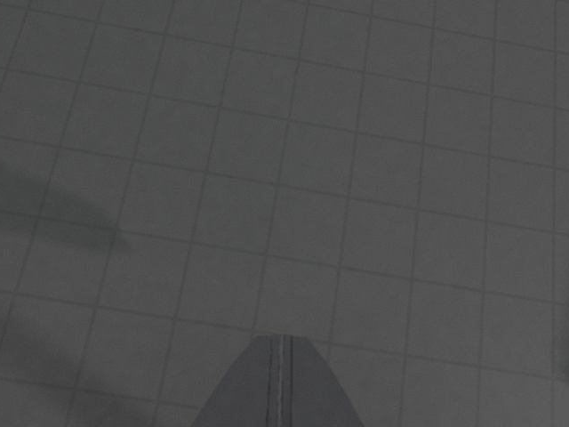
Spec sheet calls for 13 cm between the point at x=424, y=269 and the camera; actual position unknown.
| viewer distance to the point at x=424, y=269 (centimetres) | 14 |
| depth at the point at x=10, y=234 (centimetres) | 14 |
